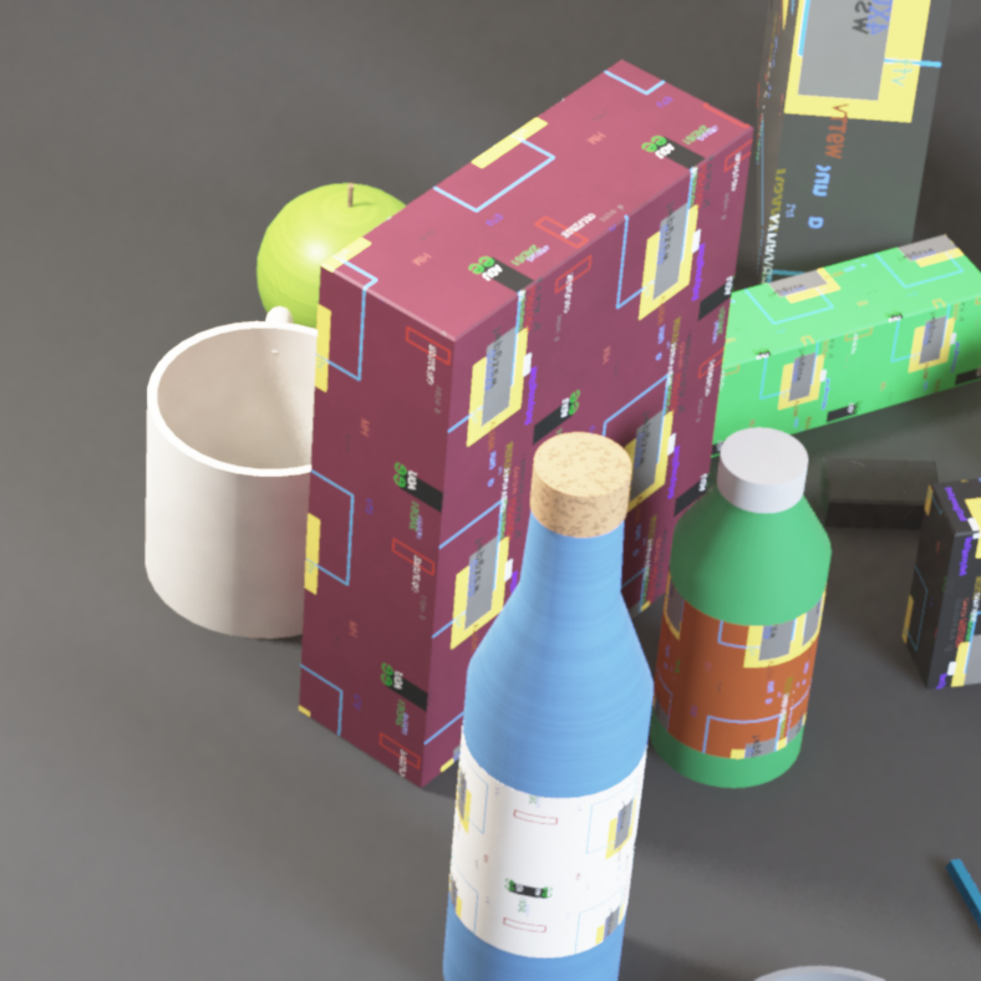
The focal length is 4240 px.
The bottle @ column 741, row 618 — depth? 1.47 m
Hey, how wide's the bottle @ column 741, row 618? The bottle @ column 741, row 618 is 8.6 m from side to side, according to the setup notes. 8.6 m can't be right. It looks like about 0.05 m.
